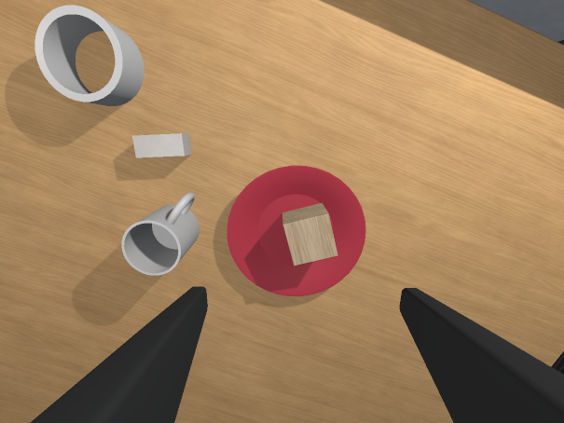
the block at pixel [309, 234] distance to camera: 33 cm
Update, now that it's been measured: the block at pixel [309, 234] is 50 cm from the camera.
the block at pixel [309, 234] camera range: 50 cm
